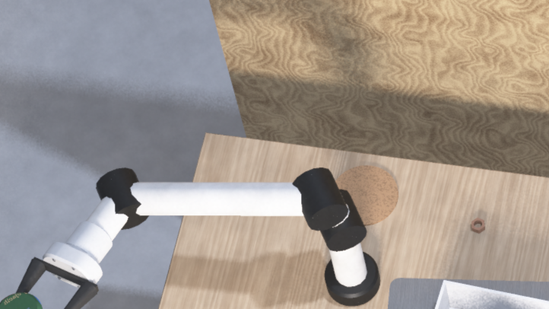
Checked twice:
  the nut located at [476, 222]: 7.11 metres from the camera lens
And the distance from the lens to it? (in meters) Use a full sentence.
The z-distance from the camera to the nut located at [476, 222] is 7.11 metres.
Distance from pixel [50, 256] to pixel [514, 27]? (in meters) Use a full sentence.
The segment joining pixel [514, 27] and pixel [50, 256] has a length of 1.06 metres.
